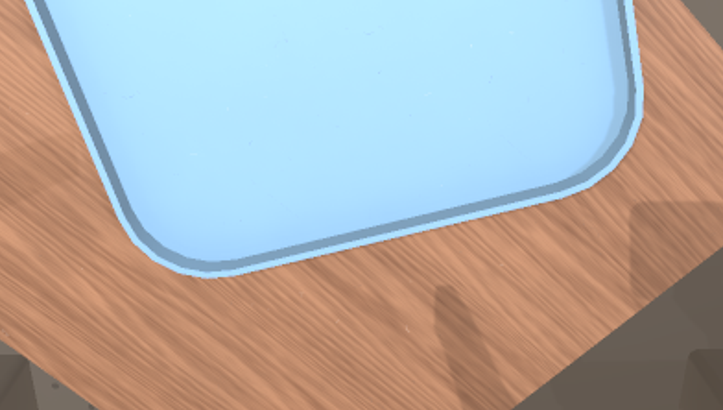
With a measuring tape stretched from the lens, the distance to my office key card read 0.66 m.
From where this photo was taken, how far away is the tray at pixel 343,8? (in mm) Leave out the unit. 364
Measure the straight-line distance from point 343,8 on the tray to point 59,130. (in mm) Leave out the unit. 160
